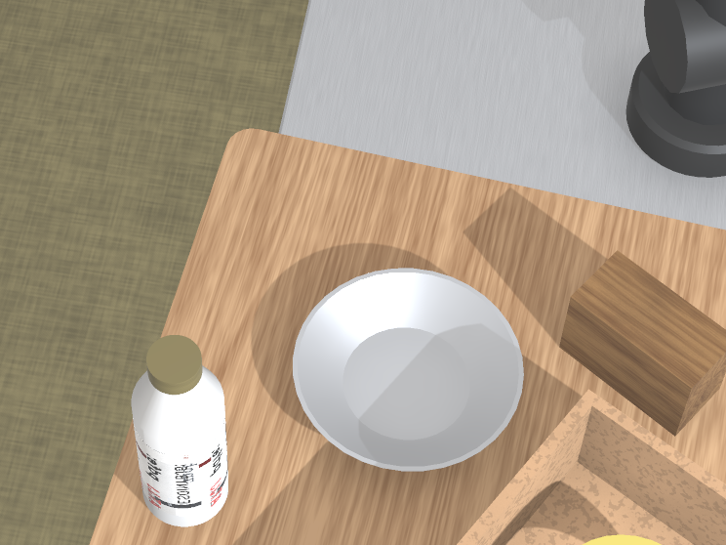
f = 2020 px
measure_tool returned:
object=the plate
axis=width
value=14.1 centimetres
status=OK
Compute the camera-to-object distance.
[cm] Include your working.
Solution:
Real size ≈ 14.1 cm (given)
Endpoints: (293, 369), (522, 369)
Apparent size = 522 - 293 = 229 px
Depth = focal length · real size / apparent size = 2020 · 14.1 / 229 = 124.4 cm
